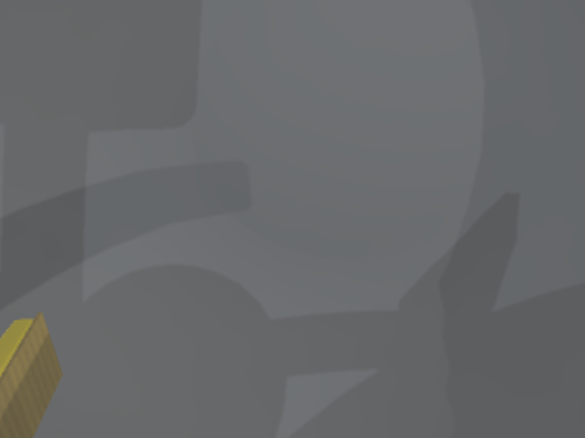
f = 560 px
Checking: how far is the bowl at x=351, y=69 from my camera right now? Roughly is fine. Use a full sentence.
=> The range from the camera to the bowl at x=351, y=69 is 5 inches.
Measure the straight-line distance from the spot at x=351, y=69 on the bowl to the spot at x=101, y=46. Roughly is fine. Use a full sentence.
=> Going straight from the spot at x=351, y=69 on the bowl to the spot at x=101, y=46 covers 2 inches.
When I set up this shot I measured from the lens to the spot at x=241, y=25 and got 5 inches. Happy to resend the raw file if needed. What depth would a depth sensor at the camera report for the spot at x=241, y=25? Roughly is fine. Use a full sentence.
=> Along the camera's viewing axis, the spot at x=241, y=25 is 5 inches out.
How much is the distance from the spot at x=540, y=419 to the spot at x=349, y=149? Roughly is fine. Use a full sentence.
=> The segment joining the spot at x=540, y=419 and the spot at x=349, y=149 has a length of 4 inches.
